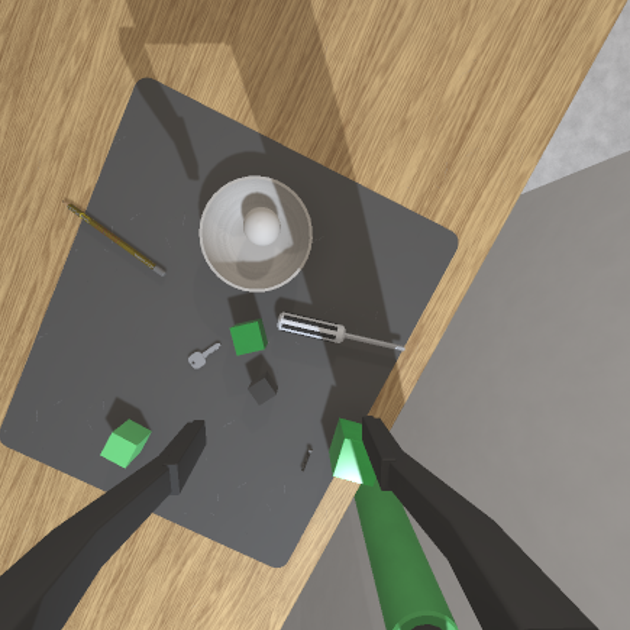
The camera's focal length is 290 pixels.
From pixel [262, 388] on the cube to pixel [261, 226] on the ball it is 177 millimeters.
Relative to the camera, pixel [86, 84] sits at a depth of 298 millimeters.
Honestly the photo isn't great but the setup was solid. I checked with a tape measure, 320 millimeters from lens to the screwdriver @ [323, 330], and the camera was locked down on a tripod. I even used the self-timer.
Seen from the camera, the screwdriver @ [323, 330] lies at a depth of 320 millimeters.
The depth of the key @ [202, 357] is 335 millimeters.
